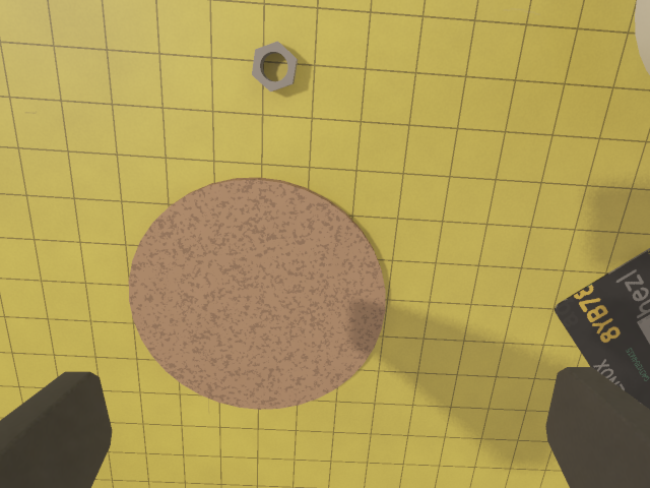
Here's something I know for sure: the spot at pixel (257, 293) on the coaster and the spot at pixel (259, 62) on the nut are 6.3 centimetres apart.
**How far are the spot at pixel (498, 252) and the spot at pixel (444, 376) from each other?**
~4.5 centimetres

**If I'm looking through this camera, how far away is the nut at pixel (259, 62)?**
~10.6 centimetres

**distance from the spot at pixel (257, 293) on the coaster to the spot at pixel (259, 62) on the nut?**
6.3 centimetres

